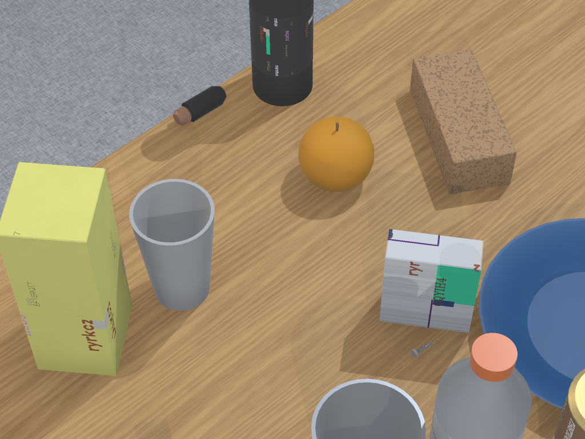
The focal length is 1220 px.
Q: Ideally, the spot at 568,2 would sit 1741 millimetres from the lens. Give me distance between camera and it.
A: 1296 millimetres.
